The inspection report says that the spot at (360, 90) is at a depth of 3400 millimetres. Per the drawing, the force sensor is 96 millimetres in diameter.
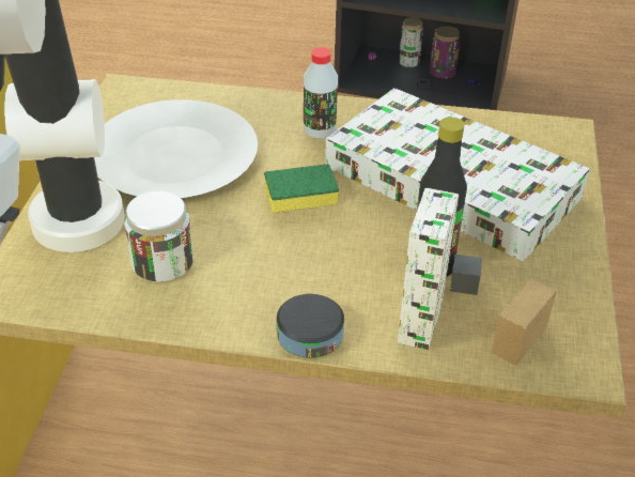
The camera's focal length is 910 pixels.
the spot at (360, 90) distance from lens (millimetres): 3400
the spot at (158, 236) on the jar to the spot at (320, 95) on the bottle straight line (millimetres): 460
